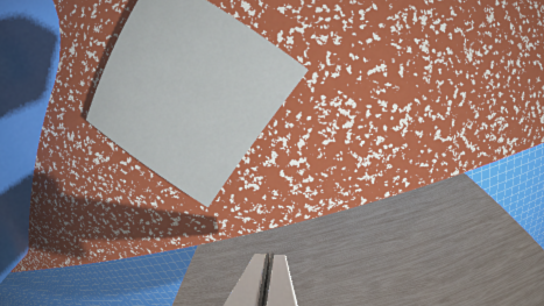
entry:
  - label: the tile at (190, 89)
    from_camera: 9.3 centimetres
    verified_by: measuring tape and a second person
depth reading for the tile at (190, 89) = 9.3 centimetres
